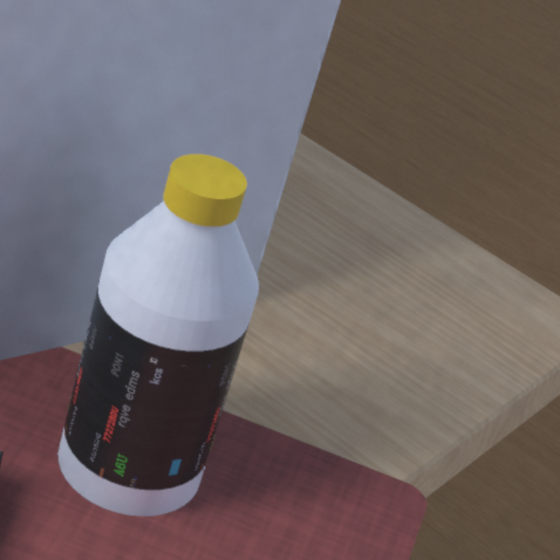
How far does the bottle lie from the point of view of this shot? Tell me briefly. The camera sees the bottle at a depth of 69.8 centimetres.
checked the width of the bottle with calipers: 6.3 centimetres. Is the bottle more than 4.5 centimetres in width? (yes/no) Yes
